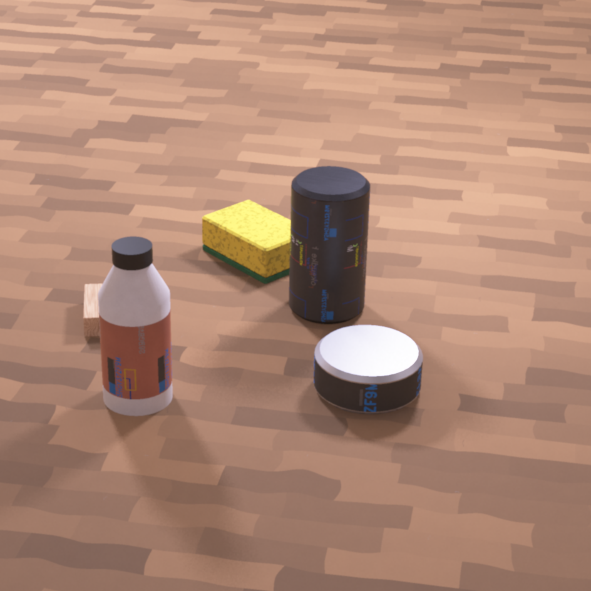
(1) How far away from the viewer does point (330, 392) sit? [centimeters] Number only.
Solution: 108.2
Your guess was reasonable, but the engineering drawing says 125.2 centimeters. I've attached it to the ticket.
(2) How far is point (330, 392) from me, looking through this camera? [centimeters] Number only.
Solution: 125.2
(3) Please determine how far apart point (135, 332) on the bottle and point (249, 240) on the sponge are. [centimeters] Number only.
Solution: 28.7
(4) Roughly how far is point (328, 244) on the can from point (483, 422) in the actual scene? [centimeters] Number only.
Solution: 23.2
